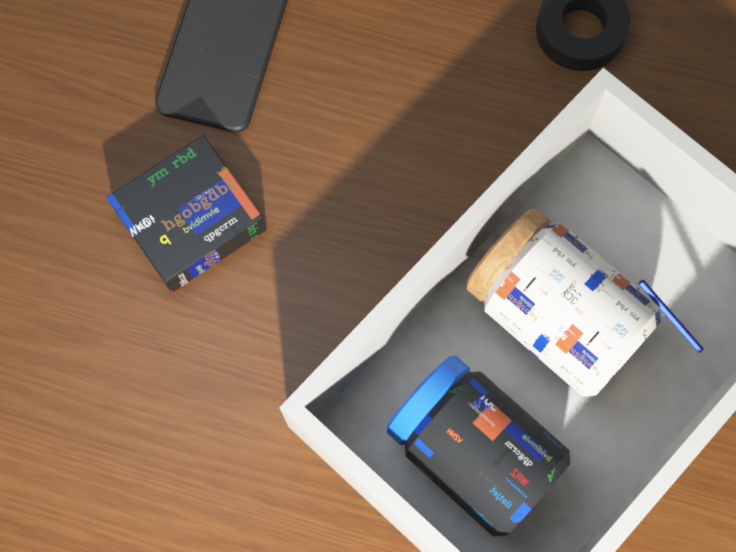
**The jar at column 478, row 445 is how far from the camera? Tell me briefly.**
Roughly 28.7 in.

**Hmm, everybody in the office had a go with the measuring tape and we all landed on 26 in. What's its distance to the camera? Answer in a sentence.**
The camera is 26 in from the jar at column 478, row 445.

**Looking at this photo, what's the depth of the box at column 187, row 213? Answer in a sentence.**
The camera is 29.2 in from the box at column 187, row 213.

